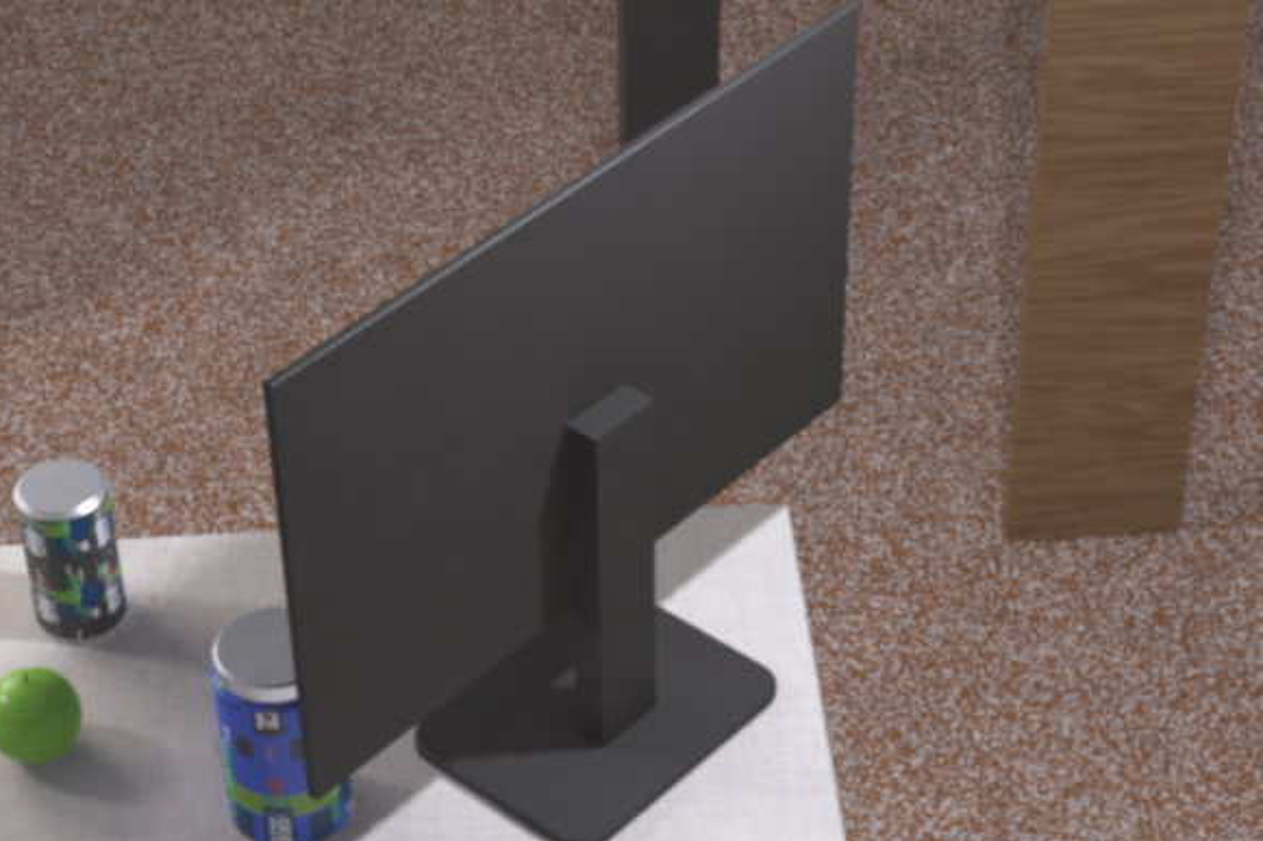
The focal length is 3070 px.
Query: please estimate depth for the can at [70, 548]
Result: 2.15 m
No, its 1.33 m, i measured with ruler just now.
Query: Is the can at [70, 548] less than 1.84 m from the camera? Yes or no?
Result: yes
